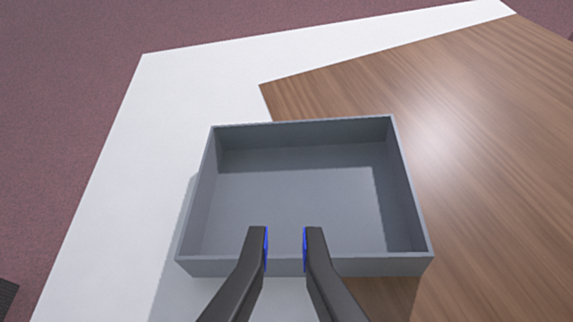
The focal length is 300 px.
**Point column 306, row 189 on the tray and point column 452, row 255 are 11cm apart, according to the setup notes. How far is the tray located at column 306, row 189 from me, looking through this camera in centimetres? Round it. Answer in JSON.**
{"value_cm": 24}

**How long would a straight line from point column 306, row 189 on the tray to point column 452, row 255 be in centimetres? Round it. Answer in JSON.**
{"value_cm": 11}

